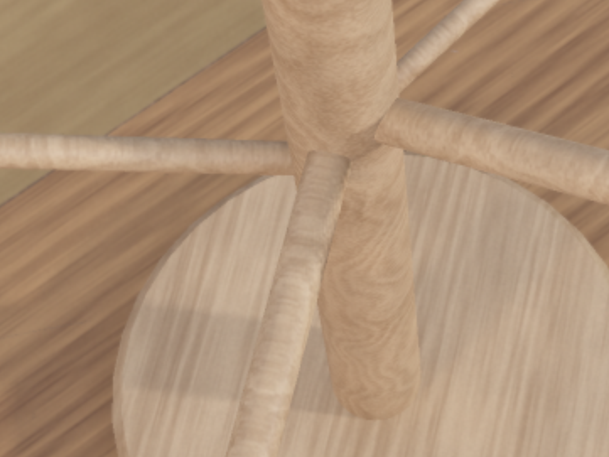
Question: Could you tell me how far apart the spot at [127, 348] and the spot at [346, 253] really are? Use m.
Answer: 0.121 metres

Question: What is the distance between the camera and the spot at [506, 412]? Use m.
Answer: 0.514 metres

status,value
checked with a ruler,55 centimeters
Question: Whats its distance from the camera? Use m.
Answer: 0.55 metres

